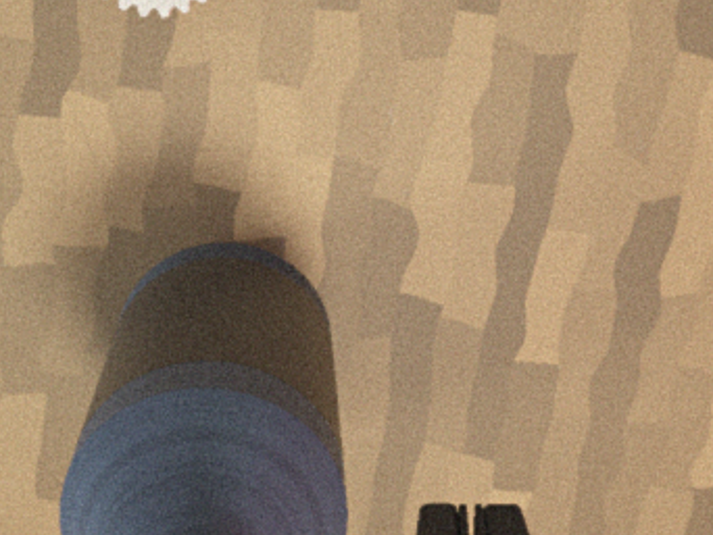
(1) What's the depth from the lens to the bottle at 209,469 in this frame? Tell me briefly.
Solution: The camera depth at the bottle at 209,469 is 27.5 centimetres.
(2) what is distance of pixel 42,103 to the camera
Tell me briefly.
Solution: The z-distance from the camera to pixel 42,103 is 37.3 centimetres.
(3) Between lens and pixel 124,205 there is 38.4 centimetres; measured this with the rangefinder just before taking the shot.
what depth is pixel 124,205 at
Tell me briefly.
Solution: The distance between the lens and pixel 124,205 is 38.4 centimetres.
